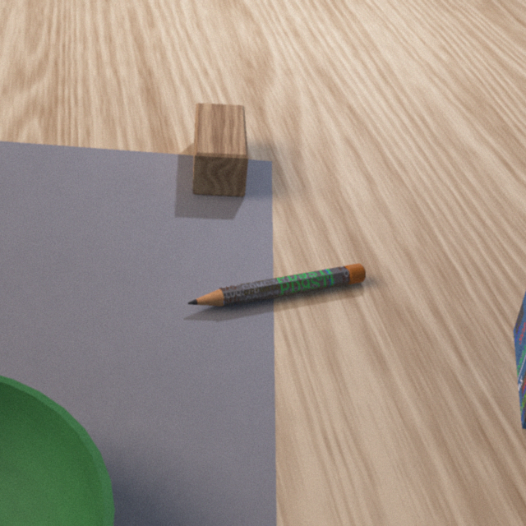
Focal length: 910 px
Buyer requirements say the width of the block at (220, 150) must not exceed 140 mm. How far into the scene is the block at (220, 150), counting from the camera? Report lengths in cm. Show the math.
Real size ~ 2.9 cm
Edge pixels: (194, 149), (248, 150)
Apparent size = sqrt((248 - 194)**2 + (150 - 149)**2) = 54 px
Depth = focal length * real size / apparent size = 910 * 2.9 / 54 = 48.9 cm
